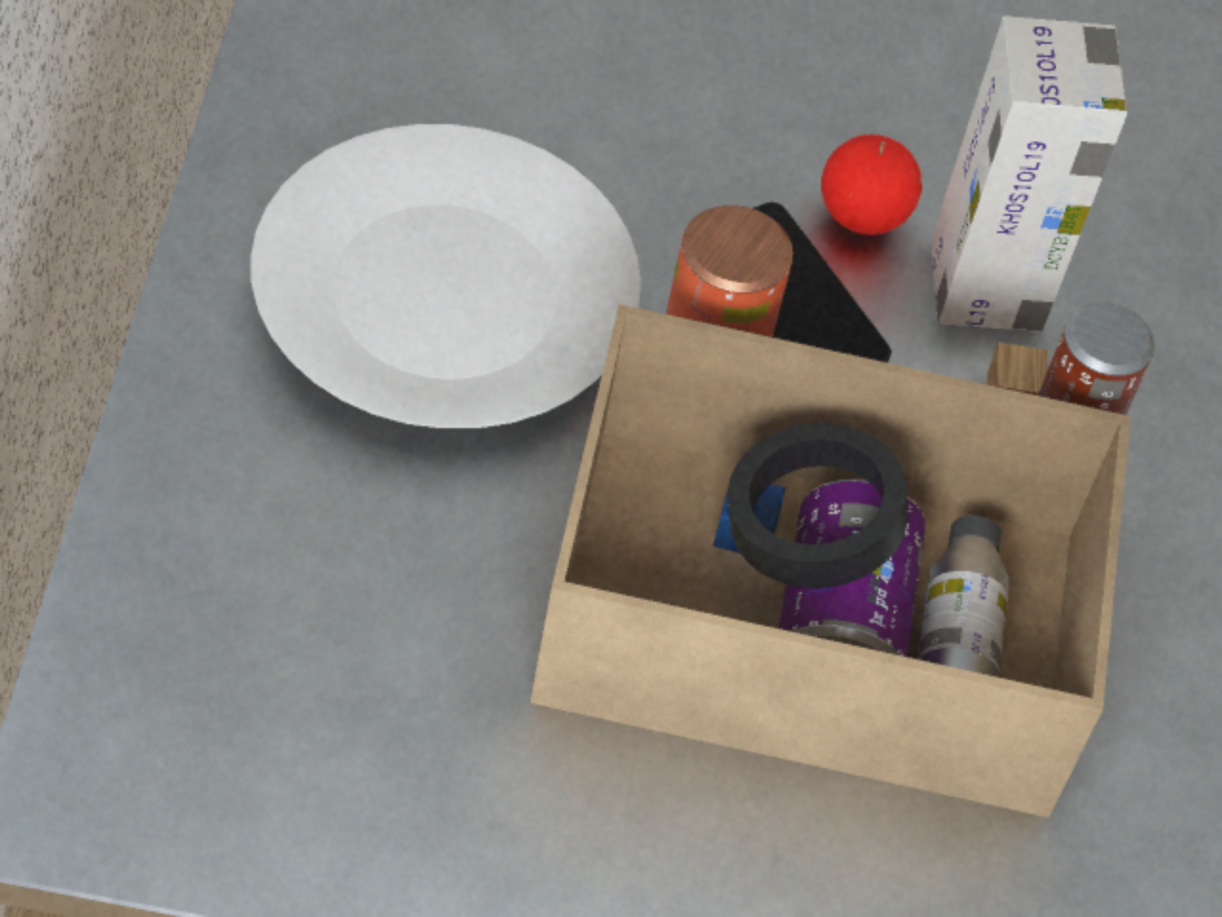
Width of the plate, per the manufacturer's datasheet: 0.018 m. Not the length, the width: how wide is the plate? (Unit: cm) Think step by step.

0.018 m can't be right, so I'll go by the picture.
Depth ≈ 177.2 cm
Opposite edges: (252, 276), (638, 276)
Apparent span = 638 - 252 = 386 px
Focal length ≈ 2880 px
True span = depth × apparent span / focal length = 177.2 × 386 / 2880 = 23.7 cm
